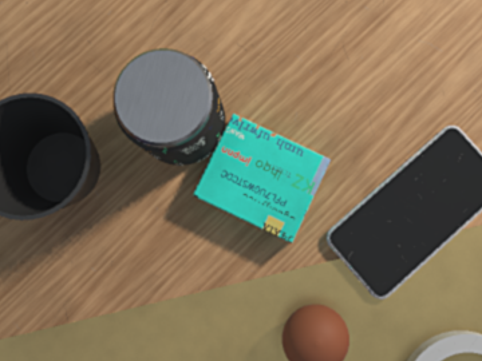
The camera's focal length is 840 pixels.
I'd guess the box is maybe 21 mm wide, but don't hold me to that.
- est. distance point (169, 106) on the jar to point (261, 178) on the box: 125 mm
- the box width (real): 84 mm
